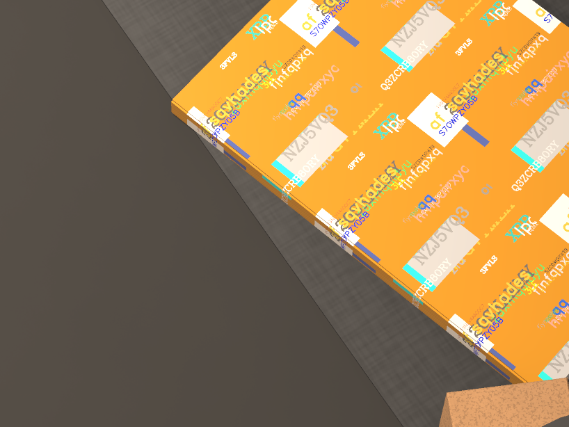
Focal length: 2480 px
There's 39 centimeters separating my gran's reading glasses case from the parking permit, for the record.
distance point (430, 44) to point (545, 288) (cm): 14
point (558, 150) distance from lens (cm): 121
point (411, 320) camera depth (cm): 118
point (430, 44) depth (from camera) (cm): 123
